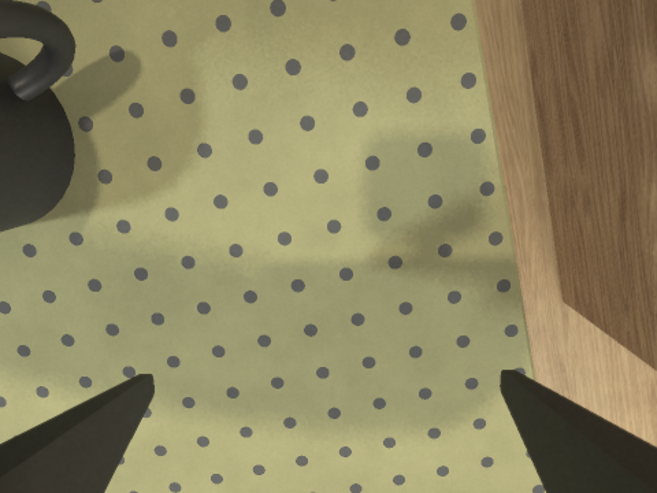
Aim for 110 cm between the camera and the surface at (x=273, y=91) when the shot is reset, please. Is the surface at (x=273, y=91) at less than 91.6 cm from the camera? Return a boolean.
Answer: true
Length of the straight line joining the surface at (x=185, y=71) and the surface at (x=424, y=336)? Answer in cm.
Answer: about 15.9 cm
